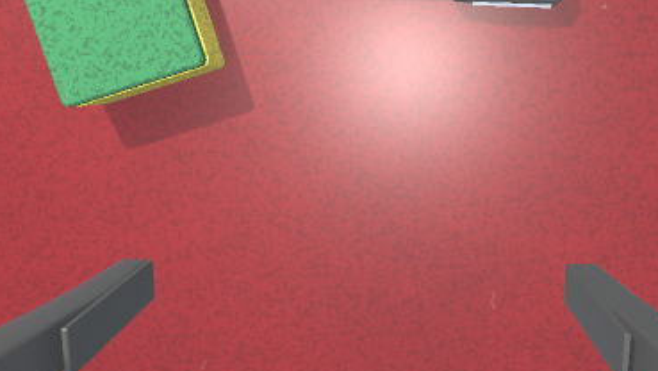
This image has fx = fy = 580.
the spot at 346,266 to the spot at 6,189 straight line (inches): 6.3
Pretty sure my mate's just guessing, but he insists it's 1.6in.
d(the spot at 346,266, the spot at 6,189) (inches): 6.3
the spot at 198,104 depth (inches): 10.3
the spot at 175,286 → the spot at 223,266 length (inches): 1
